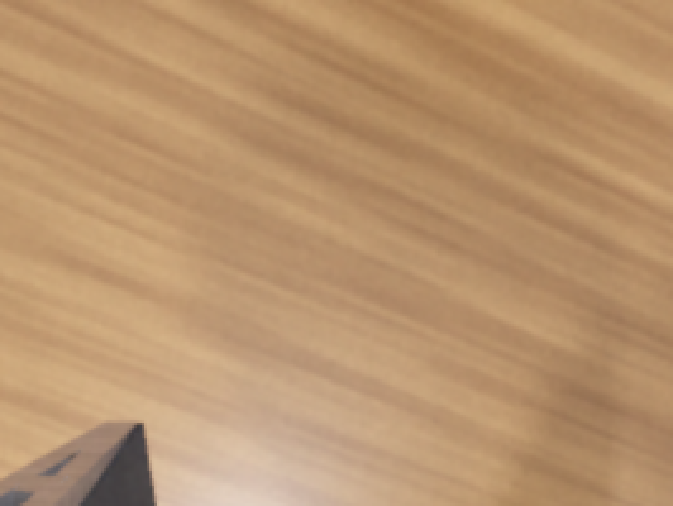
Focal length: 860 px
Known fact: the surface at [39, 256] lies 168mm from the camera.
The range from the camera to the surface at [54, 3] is 152mm.
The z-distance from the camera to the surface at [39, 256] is 168mm.
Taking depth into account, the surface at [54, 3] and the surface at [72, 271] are 47mm apart.
